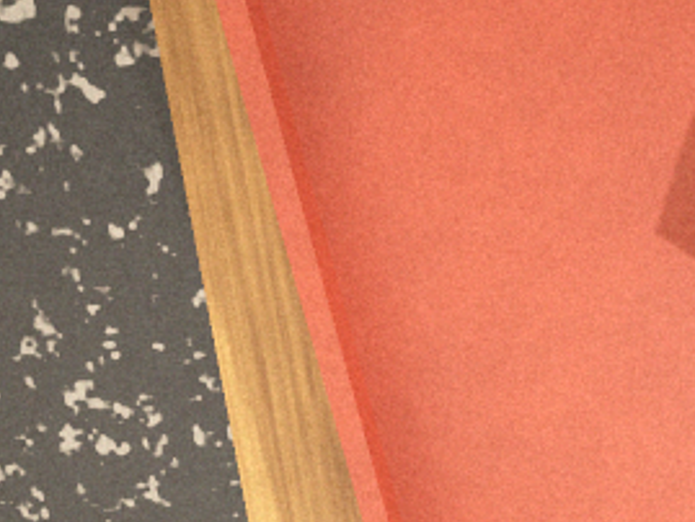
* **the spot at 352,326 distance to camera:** 24 cm
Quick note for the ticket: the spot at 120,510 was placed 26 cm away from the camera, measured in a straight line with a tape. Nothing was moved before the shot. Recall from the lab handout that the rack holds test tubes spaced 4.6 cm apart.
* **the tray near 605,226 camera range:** 23 cm
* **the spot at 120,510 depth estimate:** 26 cm
